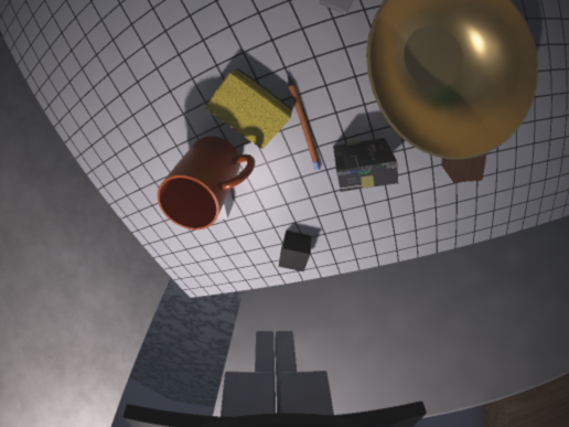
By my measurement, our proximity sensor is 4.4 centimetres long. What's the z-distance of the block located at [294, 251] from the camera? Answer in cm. 42.6 centimetres
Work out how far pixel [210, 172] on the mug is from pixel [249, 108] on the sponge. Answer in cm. 8.7 centimetres
